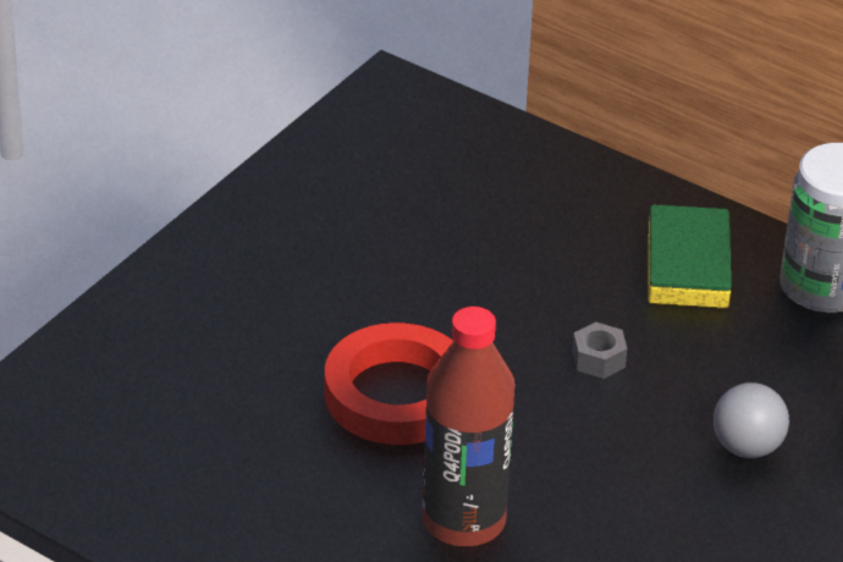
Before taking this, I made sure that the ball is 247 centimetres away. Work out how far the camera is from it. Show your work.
Distance ~ 247.0 cm (given)
There's nothing to calculate: the depth is 247.0 cm.
